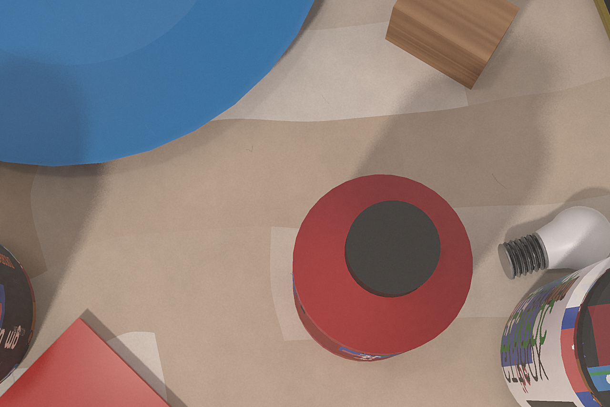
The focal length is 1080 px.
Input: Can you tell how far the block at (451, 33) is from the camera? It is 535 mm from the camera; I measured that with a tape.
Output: The stated value is 535 mm.
